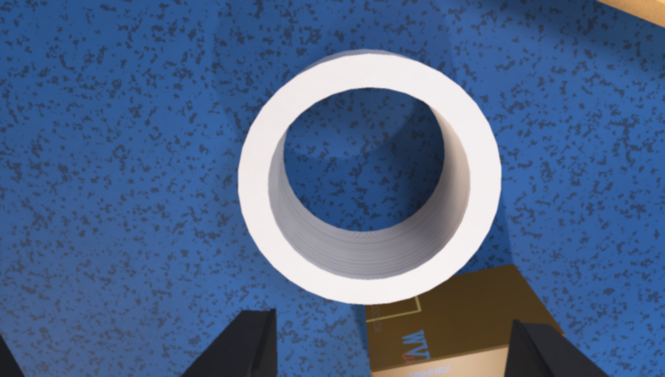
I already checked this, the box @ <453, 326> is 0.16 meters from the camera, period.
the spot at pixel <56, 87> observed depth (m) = 0.171
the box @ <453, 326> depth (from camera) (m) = 0.16
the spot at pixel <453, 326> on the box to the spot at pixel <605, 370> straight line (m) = 0.094
